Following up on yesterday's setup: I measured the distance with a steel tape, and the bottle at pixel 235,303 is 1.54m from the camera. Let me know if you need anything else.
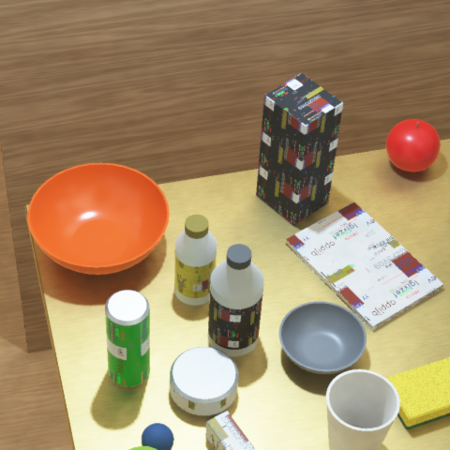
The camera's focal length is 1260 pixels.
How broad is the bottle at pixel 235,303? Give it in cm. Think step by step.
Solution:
Distance ≈ 154.0 cm (given)
Endpoints: (209, 297), (262, 302)
Size in pixels = √((262 − 209)² + (302 − 297)²) = 53 px
True size = distance × size in pixels / focal length = 154.0 × 53 / 1260 = 6.5 cm
